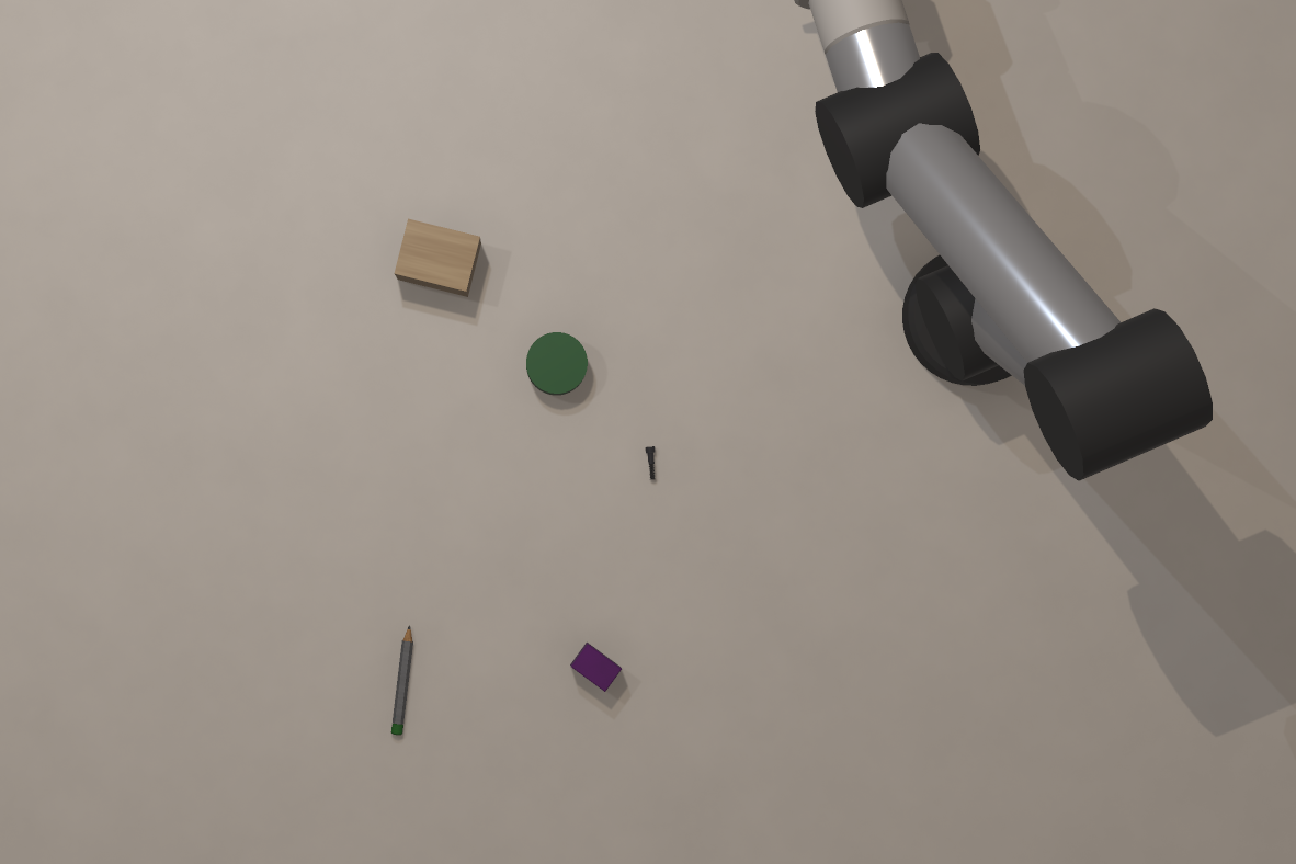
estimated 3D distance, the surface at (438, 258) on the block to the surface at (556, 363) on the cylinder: 0.12 m
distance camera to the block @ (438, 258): 1.68 m
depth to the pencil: 1.7 m
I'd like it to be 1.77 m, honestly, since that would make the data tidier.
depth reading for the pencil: 1.7 m
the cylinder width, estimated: 0.05 m
